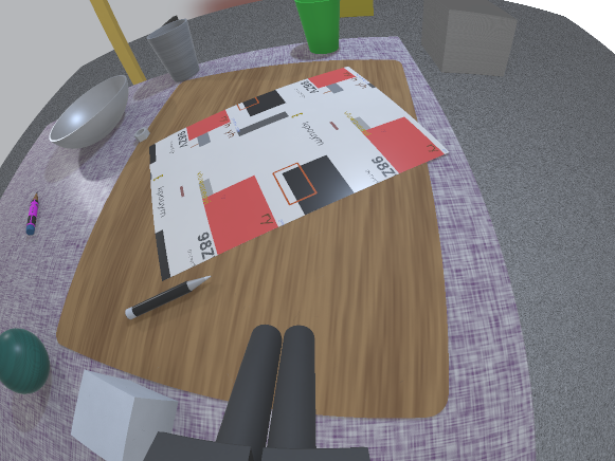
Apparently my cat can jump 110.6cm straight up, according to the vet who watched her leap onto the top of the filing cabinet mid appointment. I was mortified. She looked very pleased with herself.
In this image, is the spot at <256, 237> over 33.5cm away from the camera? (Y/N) N
